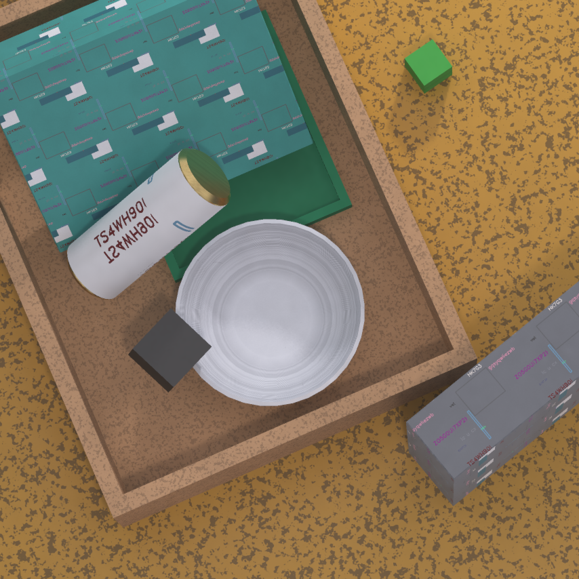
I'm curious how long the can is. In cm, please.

14 cm

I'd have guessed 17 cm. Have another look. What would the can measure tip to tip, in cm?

14 cm

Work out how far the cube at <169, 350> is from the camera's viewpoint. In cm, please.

236 cm

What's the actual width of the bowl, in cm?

13 cm

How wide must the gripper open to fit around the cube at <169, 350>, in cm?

5 cm

